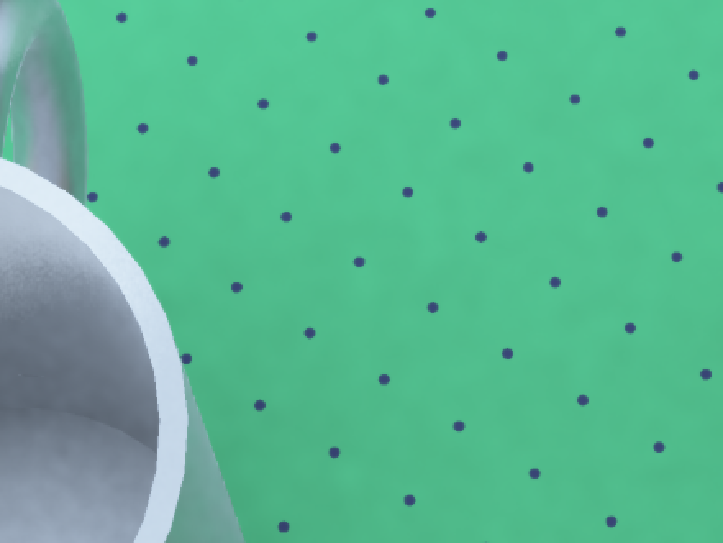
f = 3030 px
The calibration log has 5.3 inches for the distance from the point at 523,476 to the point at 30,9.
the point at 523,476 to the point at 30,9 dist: 5.3 inches
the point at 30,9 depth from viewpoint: 18 inches
